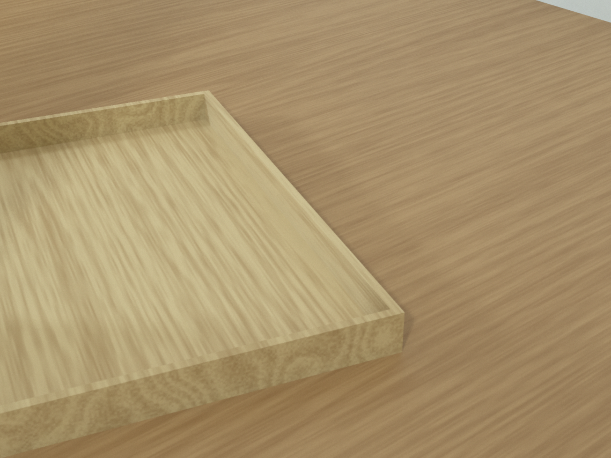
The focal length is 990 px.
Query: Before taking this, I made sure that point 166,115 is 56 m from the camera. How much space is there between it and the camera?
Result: 56 m can't be right. It looks like about 56 cm.
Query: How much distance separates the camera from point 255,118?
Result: 57.9 cm
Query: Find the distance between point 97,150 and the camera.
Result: 53.6 cm
